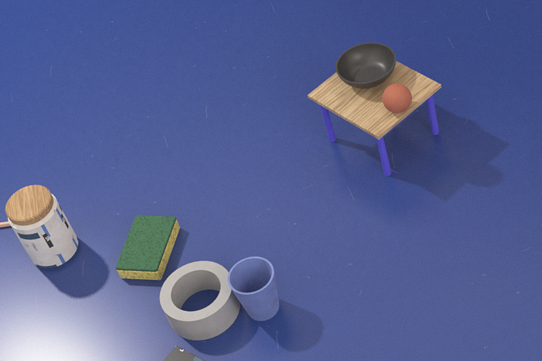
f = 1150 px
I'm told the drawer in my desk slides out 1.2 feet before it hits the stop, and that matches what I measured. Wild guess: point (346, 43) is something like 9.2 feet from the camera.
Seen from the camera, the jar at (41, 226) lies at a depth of 5.8 feet.
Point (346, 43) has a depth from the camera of 6.7 feet.
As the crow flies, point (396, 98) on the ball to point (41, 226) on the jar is 1.9 feet.
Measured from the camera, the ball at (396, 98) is 5.6 feet away.
